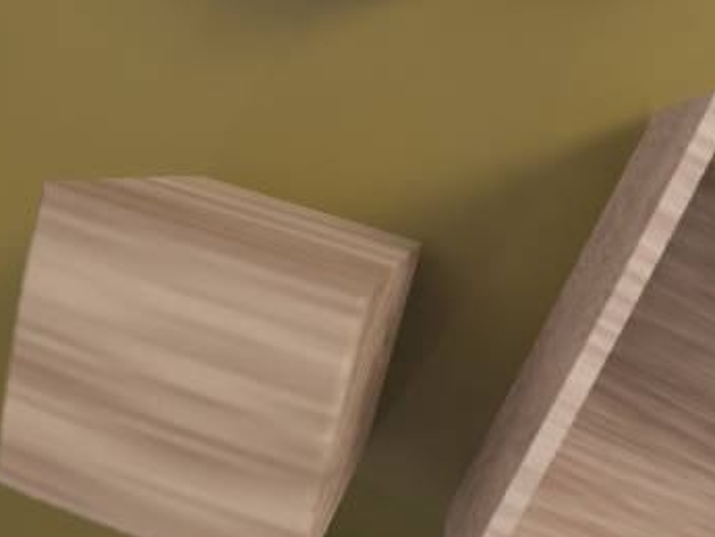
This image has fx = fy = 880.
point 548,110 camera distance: 189 millimeters
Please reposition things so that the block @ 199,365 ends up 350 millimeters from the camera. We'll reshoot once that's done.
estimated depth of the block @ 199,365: 127 millimeters
